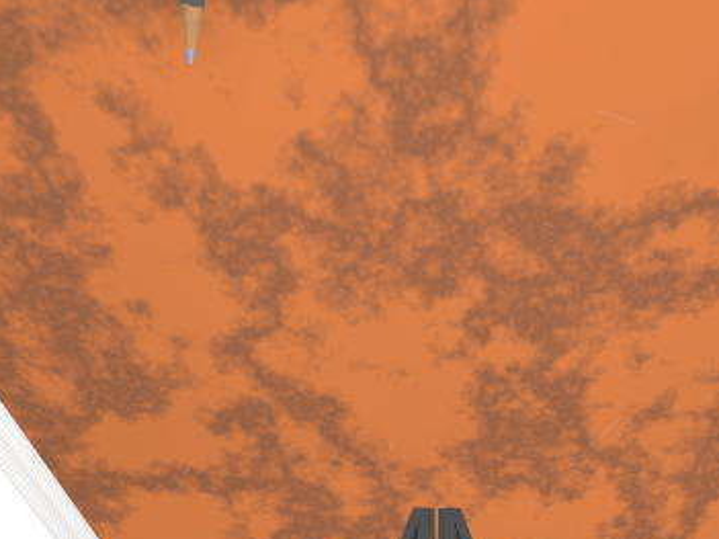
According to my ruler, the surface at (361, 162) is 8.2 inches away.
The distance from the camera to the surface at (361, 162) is 8.2 inches.
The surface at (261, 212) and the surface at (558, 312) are 4.8 inches apart.
